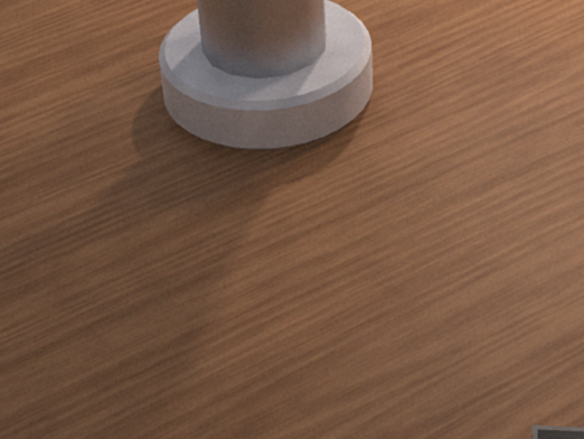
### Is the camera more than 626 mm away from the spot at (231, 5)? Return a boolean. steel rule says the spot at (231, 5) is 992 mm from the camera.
true

